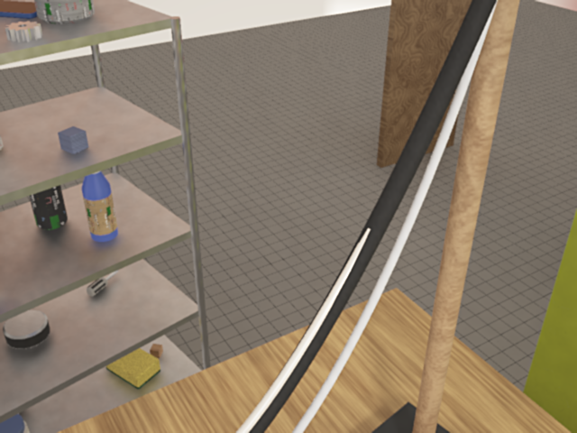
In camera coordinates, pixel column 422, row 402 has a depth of 48.6 centimeters.
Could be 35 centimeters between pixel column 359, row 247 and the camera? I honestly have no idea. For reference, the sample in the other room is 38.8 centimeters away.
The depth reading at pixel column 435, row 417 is 49.1 centimeters.
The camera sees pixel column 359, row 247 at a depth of 33.1 centimeters.
